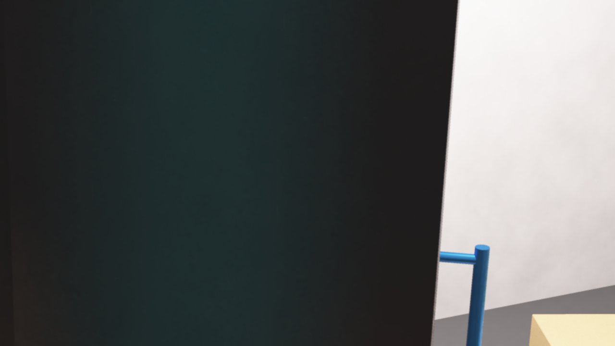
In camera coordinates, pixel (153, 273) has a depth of 731 mm.
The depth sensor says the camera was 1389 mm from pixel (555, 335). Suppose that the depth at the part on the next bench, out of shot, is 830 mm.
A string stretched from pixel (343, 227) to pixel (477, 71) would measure 861 mm.
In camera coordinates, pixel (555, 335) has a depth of 1389 mm.
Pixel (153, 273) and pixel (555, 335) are 800 mm apart.
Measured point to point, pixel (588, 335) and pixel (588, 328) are 17 mm apart.
